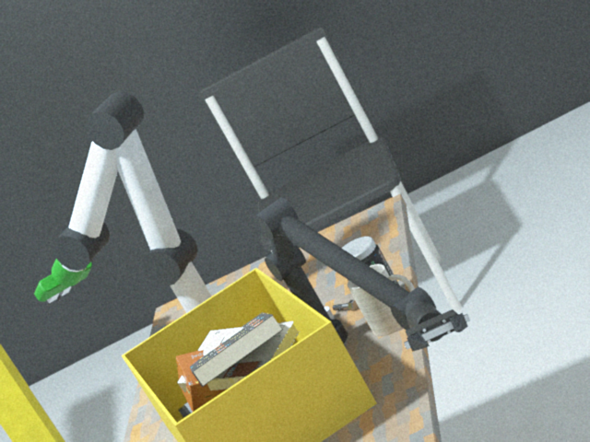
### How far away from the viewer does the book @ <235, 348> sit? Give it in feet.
7.6 ft

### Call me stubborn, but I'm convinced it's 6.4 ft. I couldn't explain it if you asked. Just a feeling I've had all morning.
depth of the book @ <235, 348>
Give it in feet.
7.6 ft

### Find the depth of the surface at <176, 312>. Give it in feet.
10.3 ft

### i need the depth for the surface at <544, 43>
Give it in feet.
16.2 ft

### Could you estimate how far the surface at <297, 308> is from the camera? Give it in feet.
8.1 ft

